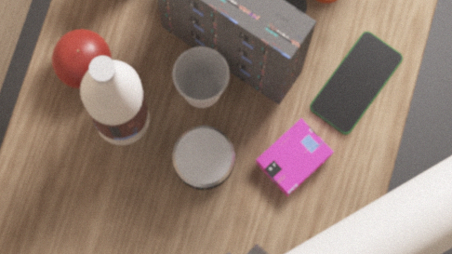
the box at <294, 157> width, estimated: 0.09 m
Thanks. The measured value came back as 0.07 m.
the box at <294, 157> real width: 0.07 m
